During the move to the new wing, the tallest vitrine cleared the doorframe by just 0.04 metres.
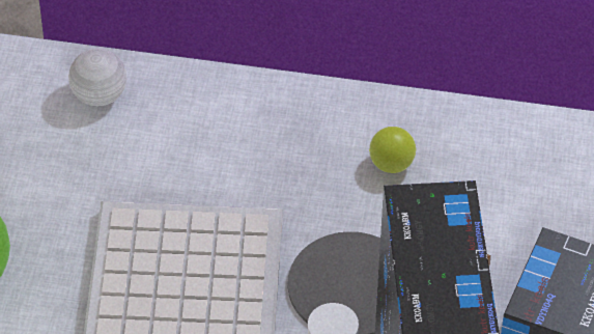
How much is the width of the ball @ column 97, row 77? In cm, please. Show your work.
Distance from the camera ≈ 167.2 cm
Edges: (68, 77), (125, 77)
Apparent span = 125 − 68 = 57 px
Focal length ≈ 2270 px
True span = distance from the camera × apparent span ÷ focal length = 167.2 × 57 ÷ 2270 = 4.2 cm
